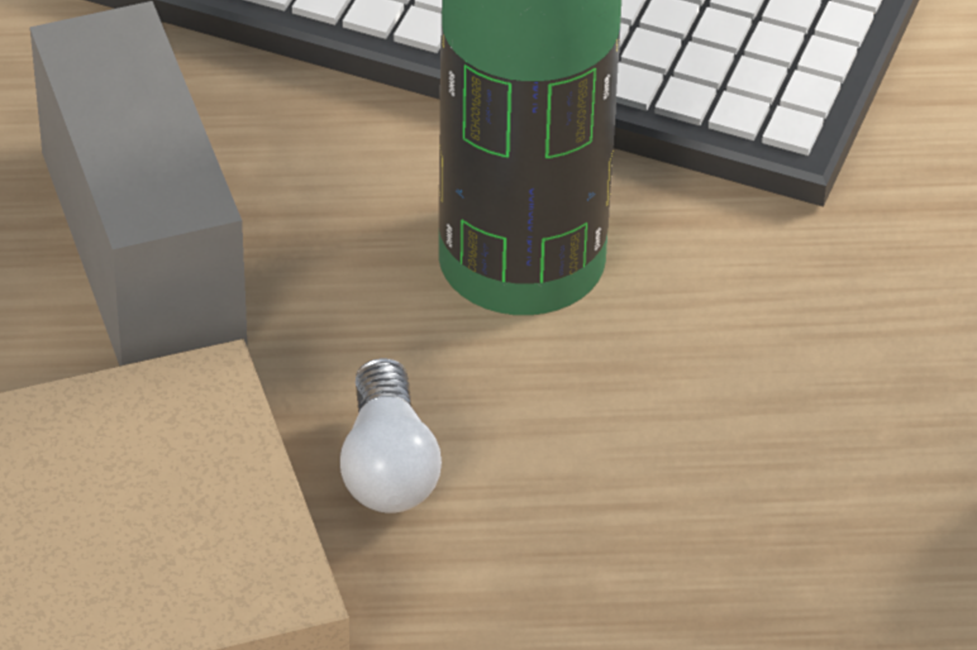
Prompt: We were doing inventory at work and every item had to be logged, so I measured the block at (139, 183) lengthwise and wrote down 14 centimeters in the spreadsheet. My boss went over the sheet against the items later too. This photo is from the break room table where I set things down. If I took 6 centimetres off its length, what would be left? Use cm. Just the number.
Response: 8

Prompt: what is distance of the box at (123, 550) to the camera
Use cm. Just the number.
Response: 124.9

